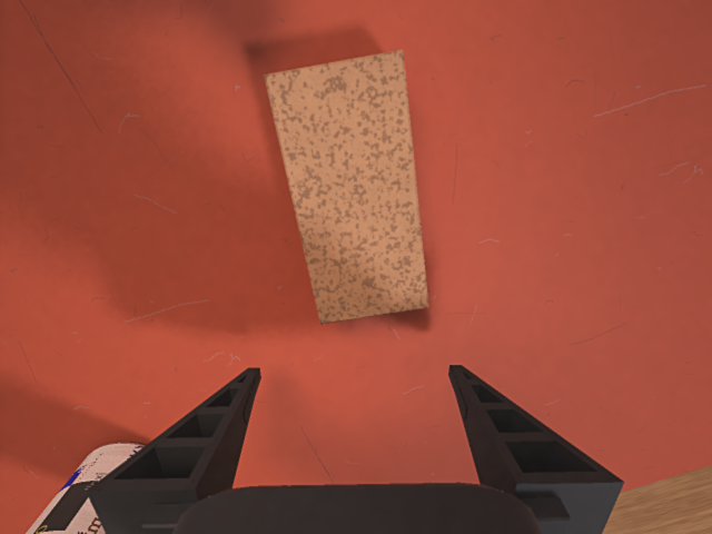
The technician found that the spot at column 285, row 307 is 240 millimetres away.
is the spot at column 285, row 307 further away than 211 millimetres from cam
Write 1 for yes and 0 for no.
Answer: 1
